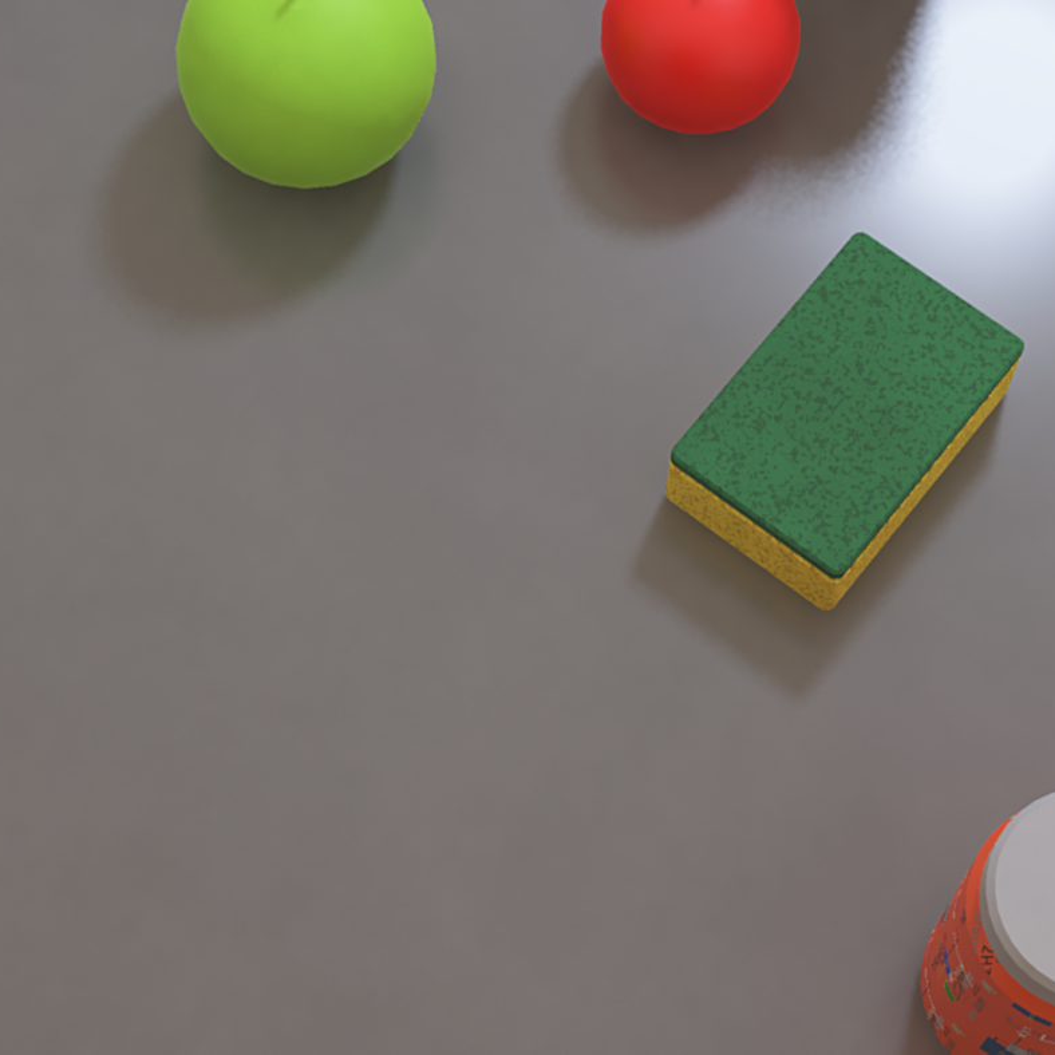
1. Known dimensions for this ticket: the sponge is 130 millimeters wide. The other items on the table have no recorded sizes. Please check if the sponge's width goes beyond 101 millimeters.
yes
